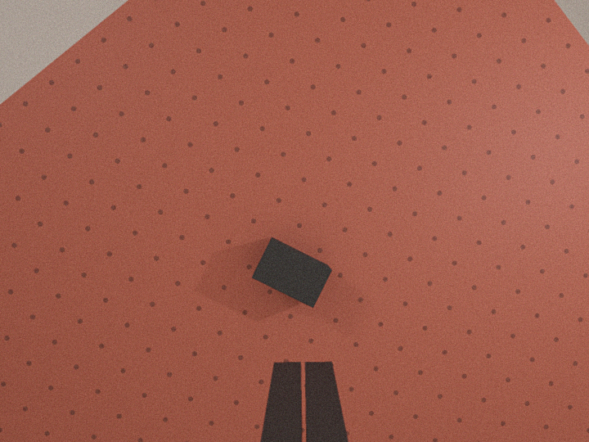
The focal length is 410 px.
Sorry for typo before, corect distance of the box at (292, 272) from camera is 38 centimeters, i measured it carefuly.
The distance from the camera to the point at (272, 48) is 41 centimeters.
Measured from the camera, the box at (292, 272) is 38 centimeters away.
